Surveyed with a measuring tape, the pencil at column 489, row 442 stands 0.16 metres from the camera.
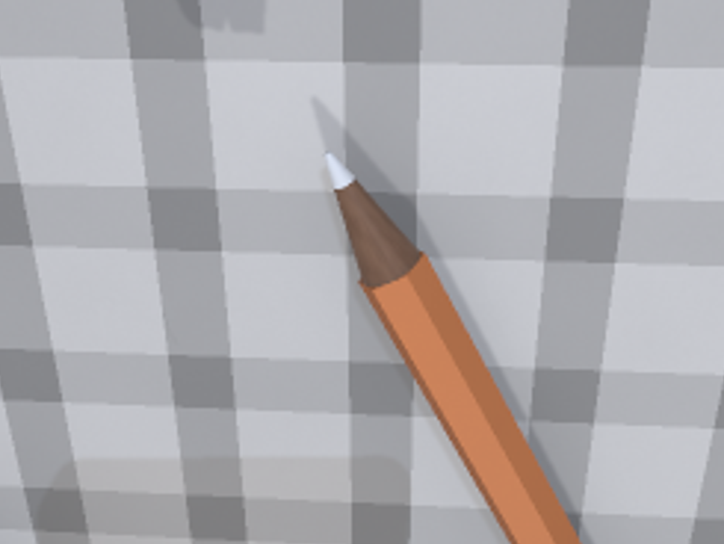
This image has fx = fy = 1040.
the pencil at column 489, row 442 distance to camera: 0.16 metres
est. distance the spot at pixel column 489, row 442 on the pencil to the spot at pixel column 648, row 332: 0.03 metres
